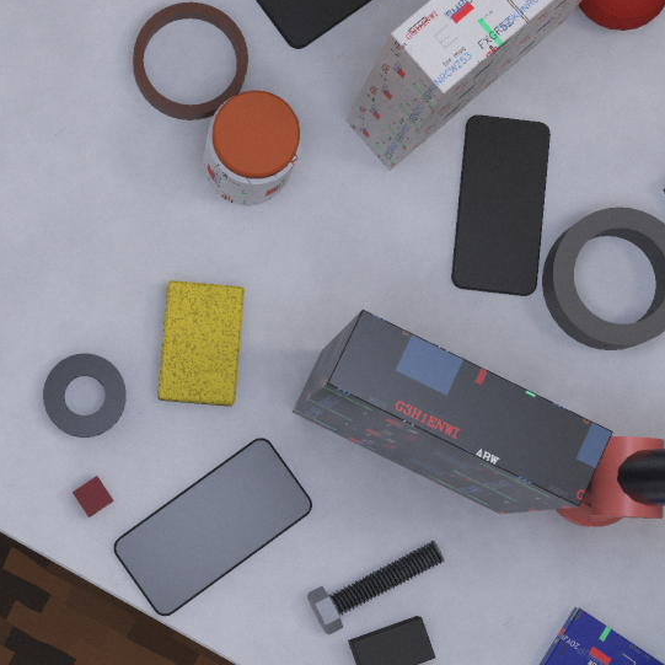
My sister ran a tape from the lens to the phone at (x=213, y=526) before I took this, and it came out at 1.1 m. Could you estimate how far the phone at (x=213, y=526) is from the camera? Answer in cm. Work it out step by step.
Depth = 110.0 cm (from the question)
There's nothing to calculate: the depth is 110.0 cm.
